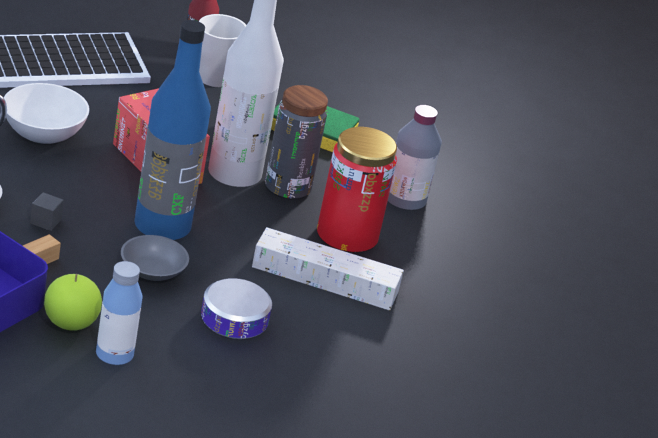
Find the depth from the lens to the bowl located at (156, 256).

2.38 m

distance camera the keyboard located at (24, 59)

2.72 m

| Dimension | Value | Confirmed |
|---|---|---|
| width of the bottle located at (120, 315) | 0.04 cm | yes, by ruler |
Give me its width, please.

That 0.04 cm doesn't fit this picture. I'd estimate 0.04 m.

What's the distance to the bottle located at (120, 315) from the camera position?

2.16 m

